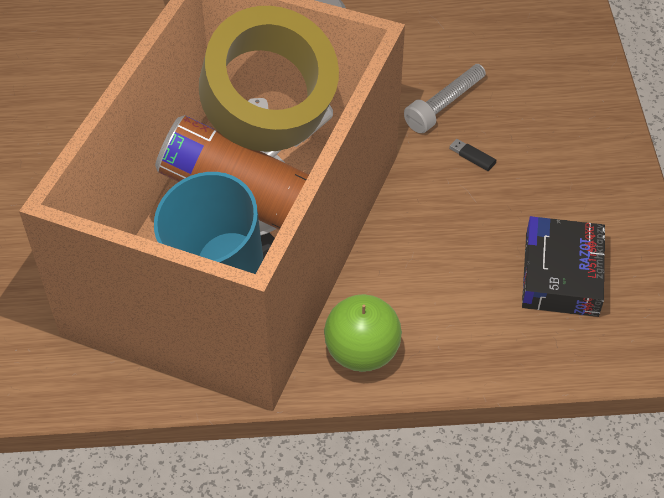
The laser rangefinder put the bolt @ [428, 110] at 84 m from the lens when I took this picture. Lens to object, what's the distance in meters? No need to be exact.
It looks closer to 1.16 m, so I'd double-check that 84 m.
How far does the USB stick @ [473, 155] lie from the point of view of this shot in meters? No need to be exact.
The camera is 1.15 m from the USB stick @ [473, 155].
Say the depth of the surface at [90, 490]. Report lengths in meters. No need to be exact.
It's about 1.8 m away.
